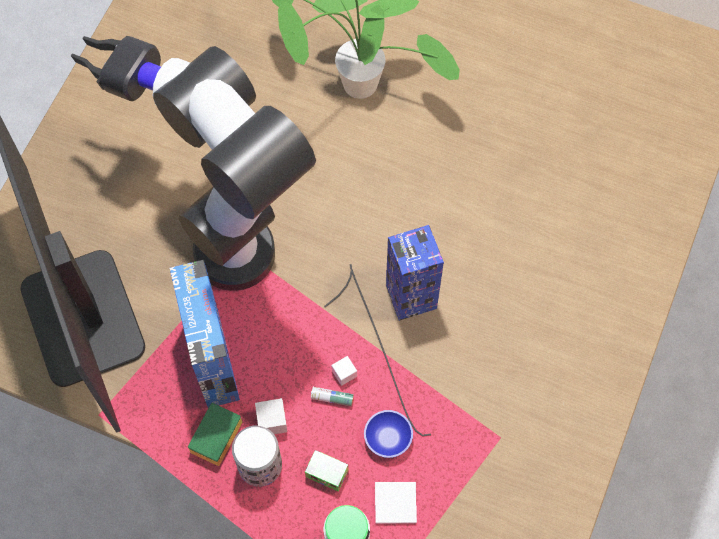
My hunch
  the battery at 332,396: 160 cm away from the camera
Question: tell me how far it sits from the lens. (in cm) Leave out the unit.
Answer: 215

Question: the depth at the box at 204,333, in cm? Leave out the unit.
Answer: 197

